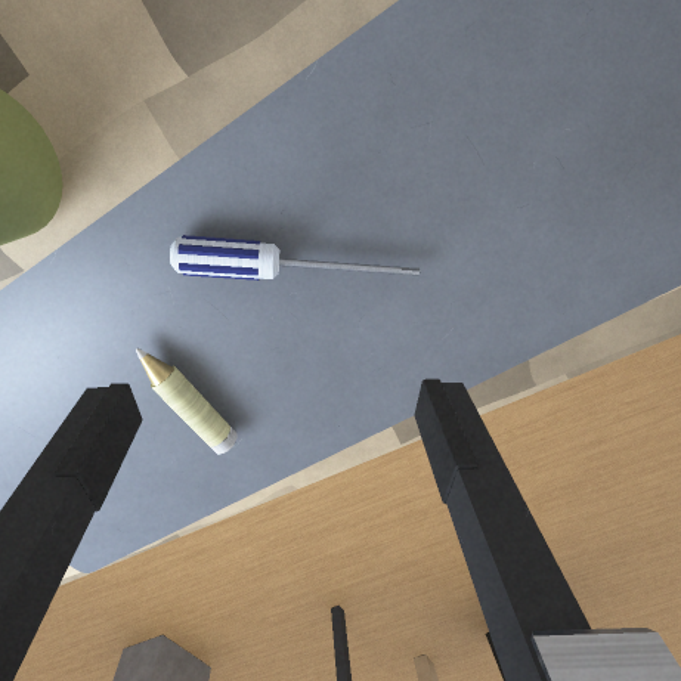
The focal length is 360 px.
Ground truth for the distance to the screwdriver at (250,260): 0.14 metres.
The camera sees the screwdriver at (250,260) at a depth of 0.14 metres.
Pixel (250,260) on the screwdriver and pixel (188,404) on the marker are 0.08 metres apart.
